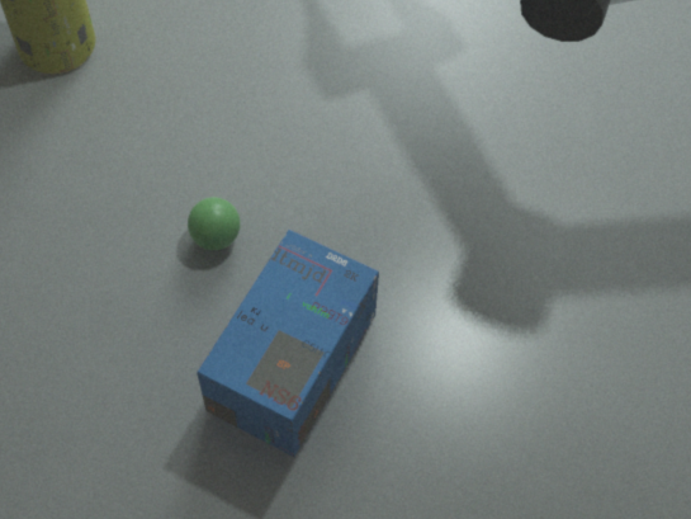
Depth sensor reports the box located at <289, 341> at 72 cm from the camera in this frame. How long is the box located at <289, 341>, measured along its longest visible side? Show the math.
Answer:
Distance from the camera ≈ 72.0 cm (as stated)
Endpoints: (238, 426), (338, 252)
Span in the image = sqrt((338 - 238)^2 + (426 - 252)^2) = 201 px
Focal length ≈ 1140 px
Actual span = distance from the camera * span in the image / focal length = 72.0 * 201 / 1140 = 12.7 cm
